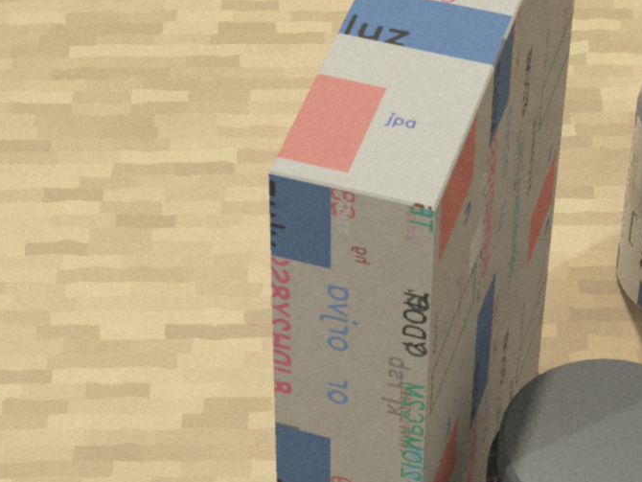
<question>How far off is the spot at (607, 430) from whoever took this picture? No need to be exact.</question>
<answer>around 83 cm</answer>
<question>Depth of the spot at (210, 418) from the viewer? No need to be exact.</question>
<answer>around 103 cm</answer>
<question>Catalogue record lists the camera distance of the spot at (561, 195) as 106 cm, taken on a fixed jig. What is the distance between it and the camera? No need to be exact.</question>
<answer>106 cm</answer>
